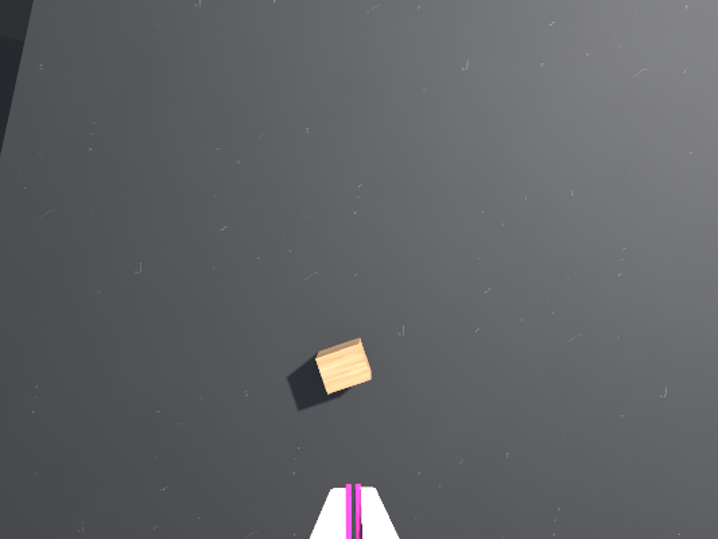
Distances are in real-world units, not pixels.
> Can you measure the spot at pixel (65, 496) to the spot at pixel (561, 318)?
43.2 centimetres
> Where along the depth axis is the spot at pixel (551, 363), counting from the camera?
41.1 centimetres
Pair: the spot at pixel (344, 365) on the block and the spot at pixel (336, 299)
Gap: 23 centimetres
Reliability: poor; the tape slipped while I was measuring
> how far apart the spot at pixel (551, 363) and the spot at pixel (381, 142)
22.6 centimetres
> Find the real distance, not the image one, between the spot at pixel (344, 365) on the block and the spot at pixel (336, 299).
5.8 centimetres
